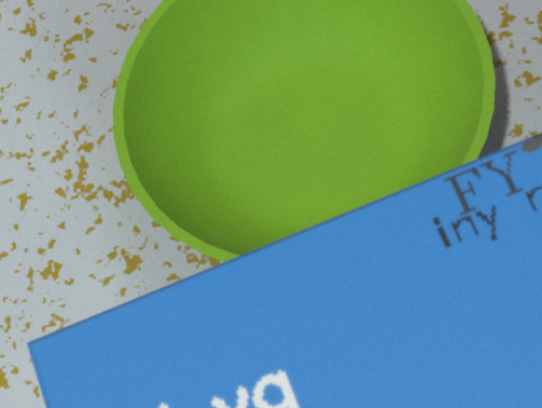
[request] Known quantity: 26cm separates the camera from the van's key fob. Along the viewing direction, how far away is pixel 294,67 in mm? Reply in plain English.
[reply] Looks like 464 mm.
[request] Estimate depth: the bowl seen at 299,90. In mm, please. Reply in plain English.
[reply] Its depth is about 461 mm.
